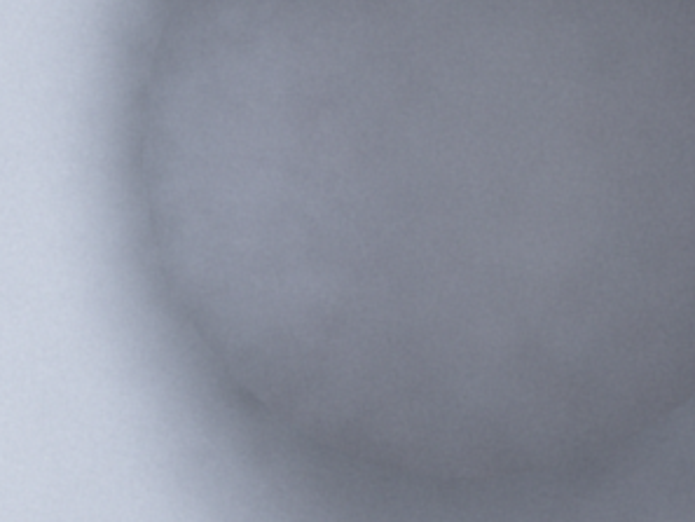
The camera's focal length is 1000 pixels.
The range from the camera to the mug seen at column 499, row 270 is 4.8in.
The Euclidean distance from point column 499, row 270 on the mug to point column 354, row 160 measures 0.9in.
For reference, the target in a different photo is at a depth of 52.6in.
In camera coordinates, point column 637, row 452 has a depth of 4.7in.
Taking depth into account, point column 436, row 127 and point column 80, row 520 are 2.7in apart.
